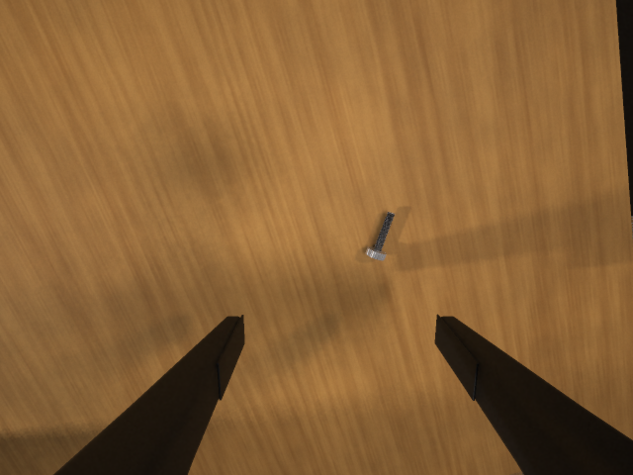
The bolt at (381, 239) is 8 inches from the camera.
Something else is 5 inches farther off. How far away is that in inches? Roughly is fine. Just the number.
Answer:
13
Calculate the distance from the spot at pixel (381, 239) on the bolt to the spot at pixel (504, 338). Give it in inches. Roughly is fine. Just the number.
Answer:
5
